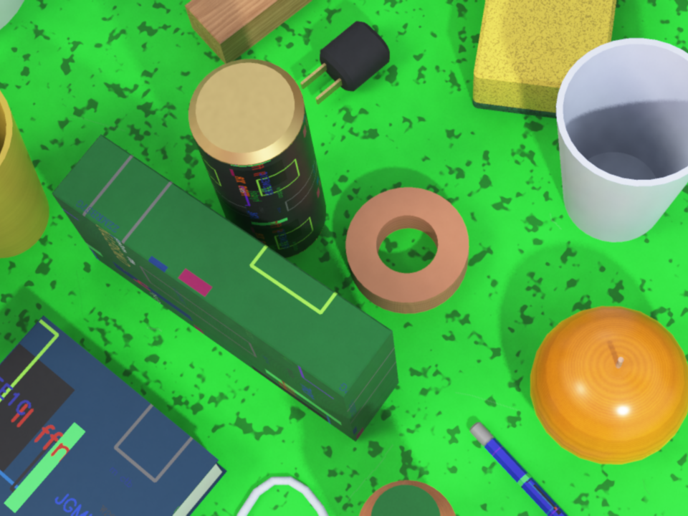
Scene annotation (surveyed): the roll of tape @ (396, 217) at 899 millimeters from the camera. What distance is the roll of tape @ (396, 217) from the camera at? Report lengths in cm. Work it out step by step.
Distance from the camera = 89.9 cm (from the question)
So the depth is 89.9 cm.
